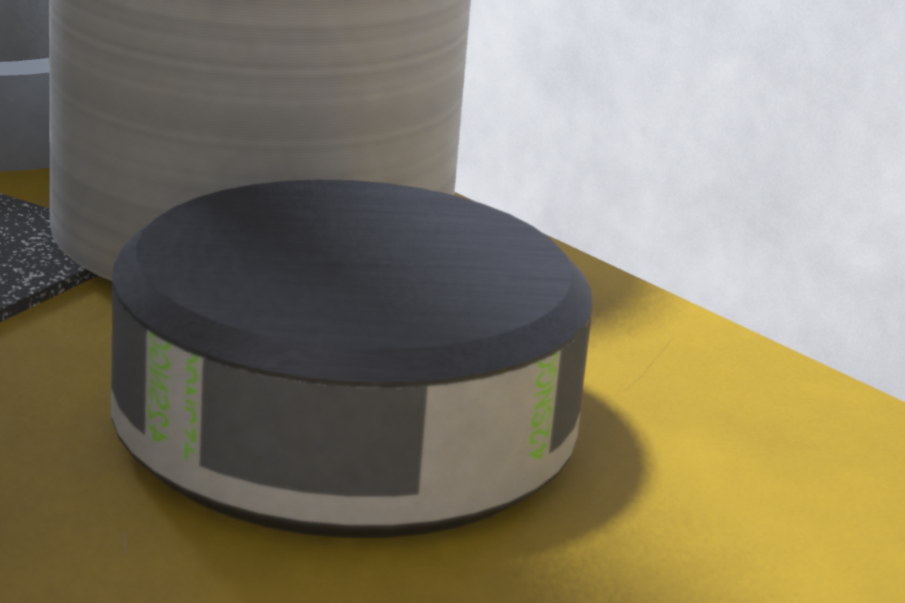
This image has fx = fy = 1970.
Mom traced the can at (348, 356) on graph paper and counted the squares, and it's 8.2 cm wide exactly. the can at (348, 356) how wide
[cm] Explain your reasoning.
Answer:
Real span = 8.2 cm (your figure)
No estimate is needed, so the answer is 8.2 cm.
